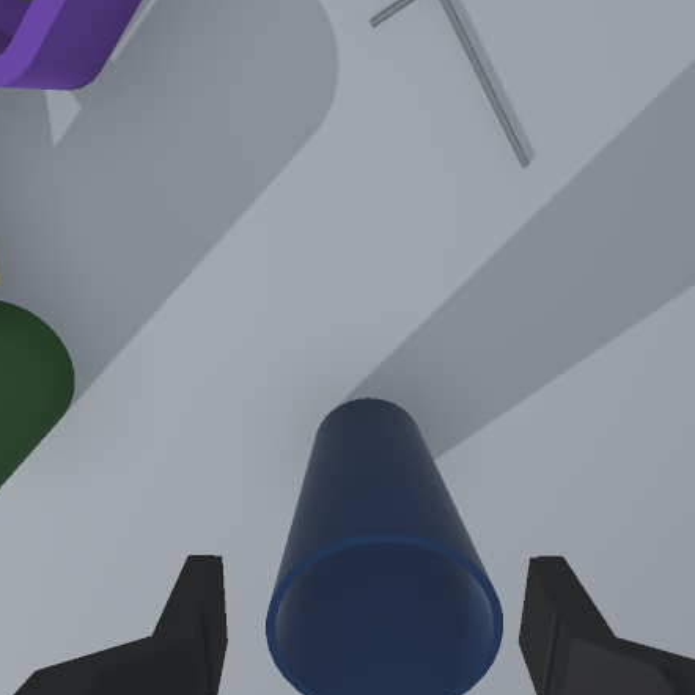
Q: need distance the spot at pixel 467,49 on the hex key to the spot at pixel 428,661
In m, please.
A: 0.217m.
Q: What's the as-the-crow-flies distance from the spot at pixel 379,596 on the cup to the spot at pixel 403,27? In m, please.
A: 0.214m.
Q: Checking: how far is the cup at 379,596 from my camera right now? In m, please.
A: 0.249m.
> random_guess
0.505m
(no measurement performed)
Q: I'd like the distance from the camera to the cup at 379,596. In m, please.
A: 0.249m.
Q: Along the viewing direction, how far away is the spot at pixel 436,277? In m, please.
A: 0.273m.
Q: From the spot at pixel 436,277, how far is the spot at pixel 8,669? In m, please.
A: 0.31m.
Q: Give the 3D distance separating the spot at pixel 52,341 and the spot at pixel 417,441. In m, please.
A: 0.16m.
